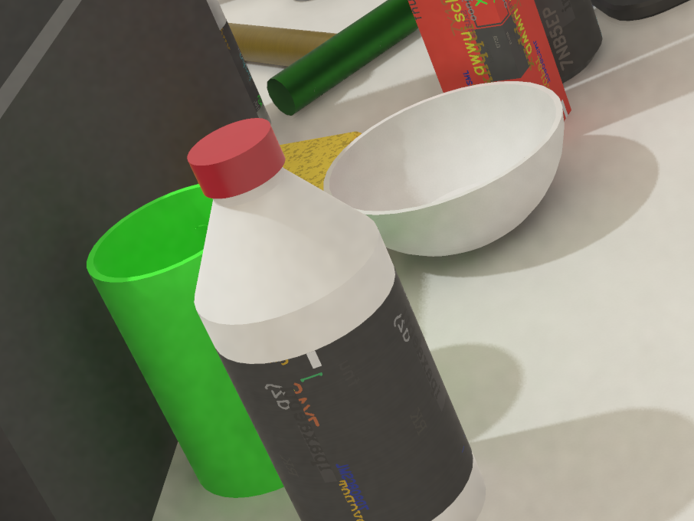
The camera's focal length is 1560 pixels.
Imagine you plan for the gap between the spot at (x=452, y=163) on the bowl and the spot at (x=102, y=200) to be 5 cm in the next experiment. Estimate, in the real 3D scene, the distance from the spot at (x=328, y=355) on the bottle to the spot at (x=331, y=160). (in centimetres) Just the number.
30
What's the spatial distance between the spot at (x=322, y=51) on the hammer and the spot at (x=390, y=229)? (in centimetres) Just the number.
29
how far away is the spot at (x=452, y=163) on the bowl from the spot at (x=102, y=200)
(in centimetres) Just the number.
20
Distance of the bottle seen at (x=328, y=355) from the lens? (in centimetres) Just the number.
52
